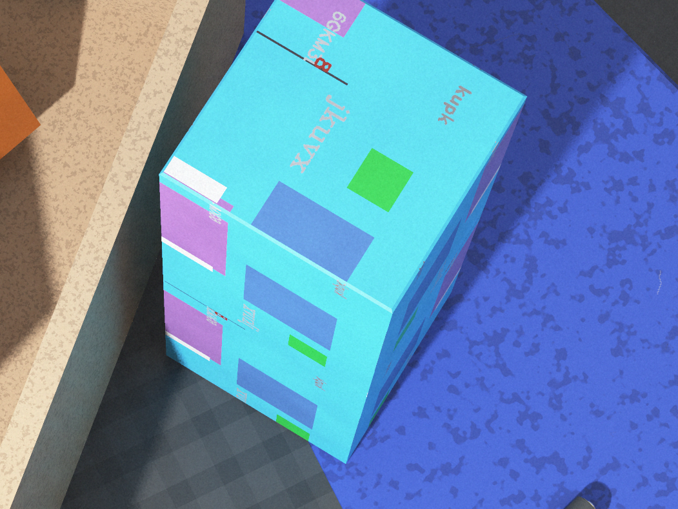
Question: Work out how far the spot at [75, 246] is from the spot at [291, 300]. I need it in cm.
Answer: Around 18 centimeters.

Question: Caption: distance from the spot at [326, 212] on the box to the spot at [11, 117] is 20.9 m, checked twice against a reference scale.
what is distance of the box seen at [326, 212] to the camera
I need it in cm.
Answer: Around 64.7 centimeters.

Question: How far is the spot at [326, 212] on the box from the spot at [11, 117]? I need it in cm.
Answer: 20.9 m can't be right. It looks like about 20.9 centimeters.

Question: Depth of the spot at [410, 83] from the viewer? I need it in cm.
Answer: Around 65.9 centimeters.

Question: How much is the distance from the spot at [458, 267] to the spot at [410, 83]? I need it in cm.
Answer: Around 16.3 centimeters.

